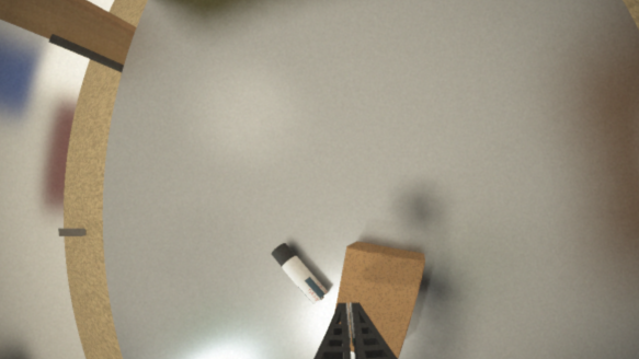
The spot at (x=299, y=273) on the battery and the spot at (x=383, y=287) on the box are 63 mm apart.
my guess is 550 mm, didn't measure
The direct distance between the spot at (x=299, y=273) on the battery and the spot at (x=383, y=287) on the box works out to 63 mm.
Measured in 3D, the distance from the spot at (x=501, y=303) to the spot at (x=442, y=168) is 107 mm.
